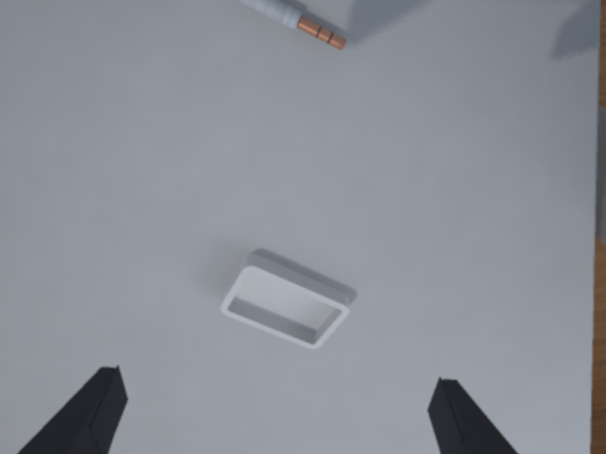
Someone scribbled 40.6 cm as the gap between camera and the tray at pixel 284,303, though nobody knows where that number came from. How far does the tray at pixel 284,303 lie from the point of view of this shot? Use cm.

35.6 cm from the camera.

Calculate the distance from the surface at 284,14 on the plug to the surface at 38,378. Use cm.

roughly 44.8 cm

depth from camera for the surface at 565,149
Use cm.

27.9 cm or so.

